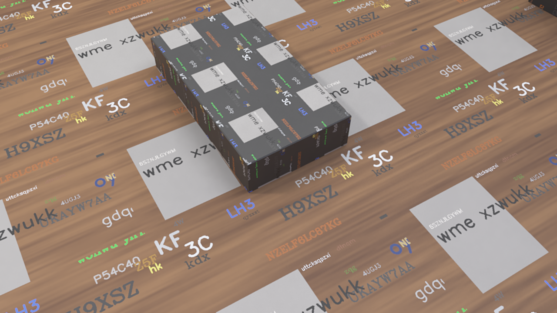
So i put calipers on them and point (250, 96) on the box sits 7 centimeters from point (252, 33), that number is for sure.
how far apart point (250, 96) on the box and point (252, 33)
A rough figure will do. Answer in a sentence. It comes to 7 centimeters.
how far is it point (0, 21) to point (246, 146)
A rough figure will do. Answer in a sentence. I get 28 centimeters.
